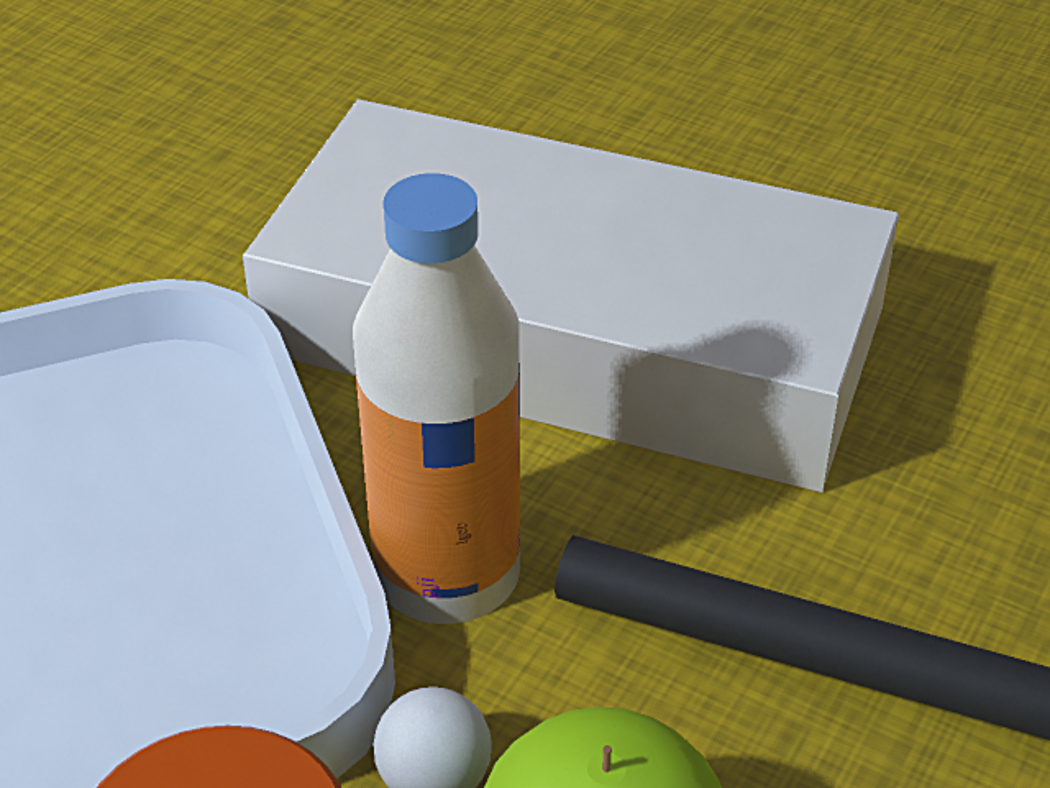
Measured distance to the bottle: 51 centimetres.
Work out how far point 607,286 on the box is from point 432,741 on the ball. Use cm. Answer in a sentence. In the real scene, point 607,286 on the box and point 432,741 on the ball are separated by 18.6 centimetres, point to point.
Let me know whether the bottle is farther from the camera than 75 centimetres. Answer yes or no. no
